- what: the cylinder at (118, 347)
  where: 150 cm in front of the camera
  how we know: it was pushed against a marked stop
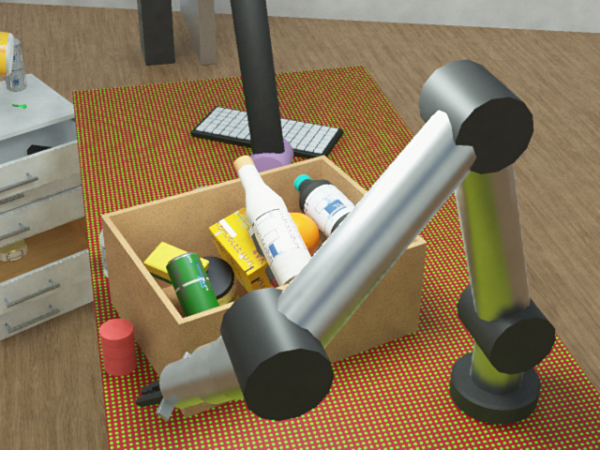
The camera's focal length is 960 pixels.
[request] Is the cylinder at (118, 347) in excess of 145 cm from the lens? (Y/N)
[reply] Y
